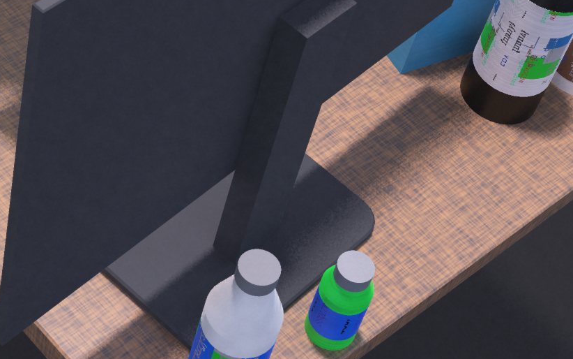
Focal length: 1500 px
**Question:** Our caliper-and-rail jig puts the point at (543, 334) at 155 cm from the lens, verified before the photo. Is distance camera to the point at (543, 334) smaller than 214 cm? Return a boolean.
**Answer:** True

